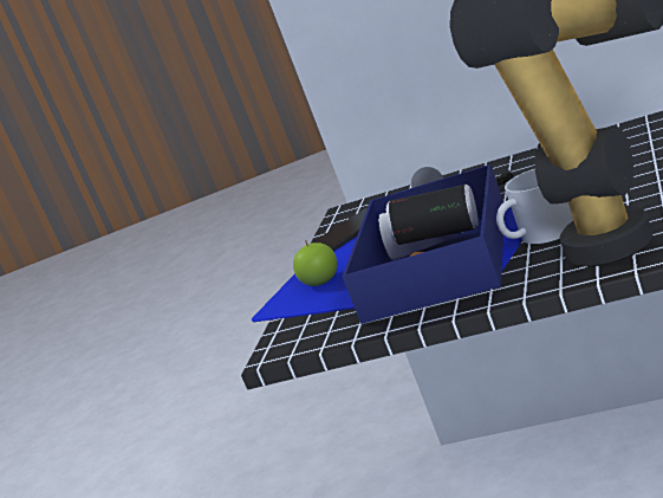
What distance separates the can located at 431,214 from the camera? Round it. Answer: Looks like 5 ft.
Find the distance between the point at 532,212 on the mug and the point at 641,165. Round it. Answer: Estimated: 1 ft.
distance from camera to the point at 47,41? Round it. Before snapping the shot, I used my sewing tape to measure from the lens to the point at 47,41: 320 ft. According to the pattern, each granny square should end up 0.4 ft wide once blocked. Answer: That 320 ft doesn't fit this picture. I'd estimate 17 ft.
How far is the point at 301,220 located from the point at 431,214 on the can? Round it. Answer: It comes to 9 ft.
